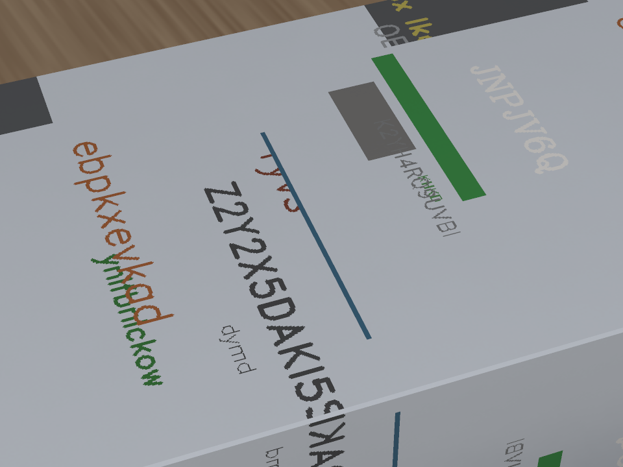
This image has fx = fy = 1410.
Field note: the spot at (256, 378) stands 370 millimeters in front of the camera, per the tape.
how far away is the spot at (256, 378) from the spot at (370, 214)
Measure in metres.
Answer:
0.07 m
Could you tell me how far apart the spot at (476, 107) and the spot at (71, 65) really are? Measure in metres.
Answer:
0.202 m
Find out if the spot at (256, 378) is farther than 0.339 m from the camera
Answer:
yes
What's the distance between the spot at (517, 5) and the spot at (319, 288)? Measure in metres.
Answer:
0.152 m
